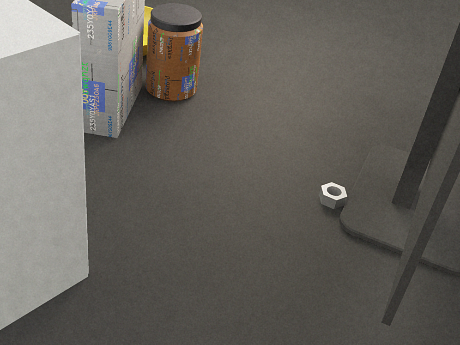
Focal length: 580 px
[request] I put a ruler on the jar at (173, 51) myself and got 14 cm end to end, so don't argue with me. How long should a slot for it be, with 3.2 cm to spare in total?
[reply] 17.2 cm
